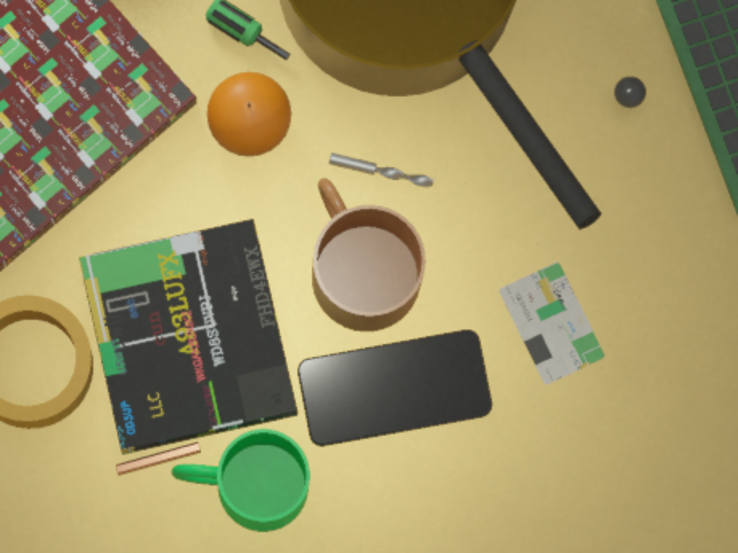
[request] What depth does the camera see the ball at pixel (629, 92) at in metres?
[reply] 3.14
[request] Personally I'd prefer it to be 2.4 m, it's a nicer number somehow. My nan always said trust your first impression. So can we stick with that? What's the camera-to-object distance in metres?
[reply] 3.14
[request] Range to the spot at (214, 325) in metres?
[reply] 3.1
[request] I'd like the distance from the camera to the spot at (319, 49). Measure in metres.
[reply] 3.09
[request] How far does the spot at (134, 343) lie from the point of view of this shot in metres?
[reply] 3.09
